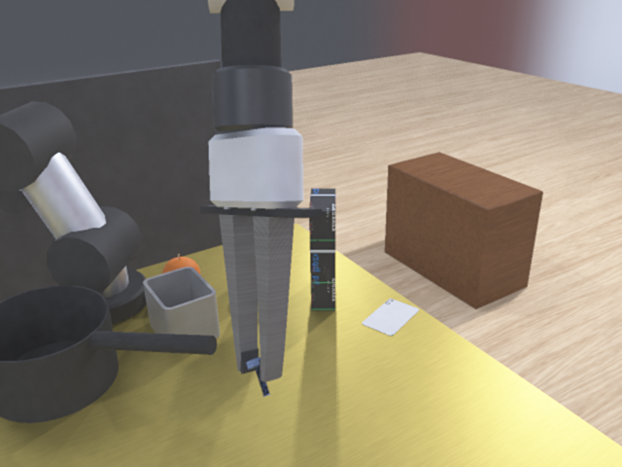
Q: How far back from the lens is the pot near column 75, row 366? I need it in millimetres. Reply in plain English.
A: Relative to the camera, the pot near column 75, row 366 sits at a depth of 722 millimetres.
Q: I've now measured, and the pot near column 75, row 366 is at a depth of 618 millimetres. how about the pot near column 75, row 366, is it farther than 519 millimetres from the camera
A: Yes
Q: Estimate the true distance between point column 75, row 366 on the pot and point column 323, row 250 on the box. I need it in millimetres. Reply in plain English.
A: As the crow flies, point column 75, row 366 on the pot to point column 323, row 250 on the box is 319 millimetres.
